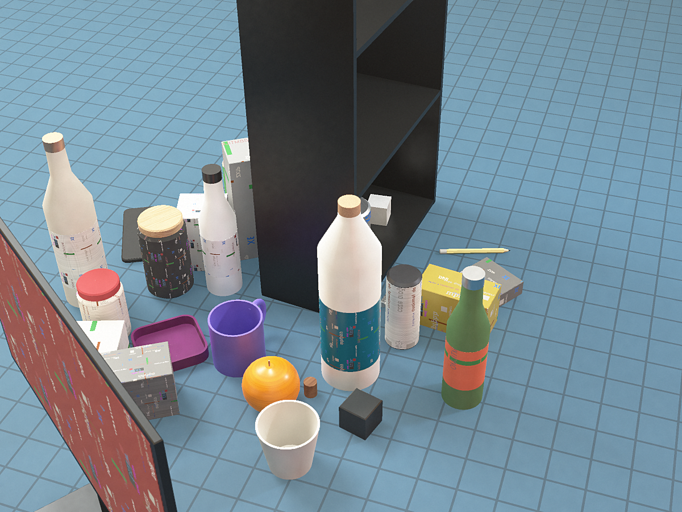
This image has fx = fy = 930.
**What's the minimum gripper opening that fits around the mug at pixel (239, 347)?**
0.08 metres

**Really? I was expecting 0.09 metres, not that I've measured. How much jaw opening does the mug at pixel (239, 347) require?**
0.08 metres

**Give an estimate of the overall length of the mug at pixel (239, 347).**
0.12 metres

